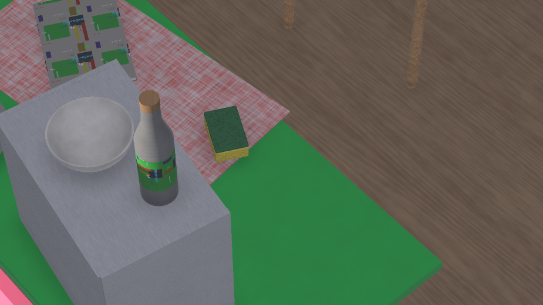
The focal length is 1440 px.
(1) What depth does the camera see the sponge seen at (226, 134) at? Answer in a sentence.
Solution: Measured from the camera, the sponge seen at (226, 134) is 2.65 m away.
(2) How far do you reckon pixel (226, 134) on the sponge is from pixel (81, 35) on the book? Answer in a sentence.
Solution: The segment joining pixel (226, 134) on the sponge and pixel (81, 35) on the book has a length of 0.39 m.
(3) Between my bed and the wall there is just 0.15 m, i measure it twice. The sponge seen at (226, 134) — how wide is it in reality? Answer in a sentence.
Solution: Width-wise, the sponge seen at (226, 134) comes in at 0.07 m.
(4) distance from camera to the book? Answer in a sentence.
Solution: Along the camera's viewing axis, the book is 2.84 m out.
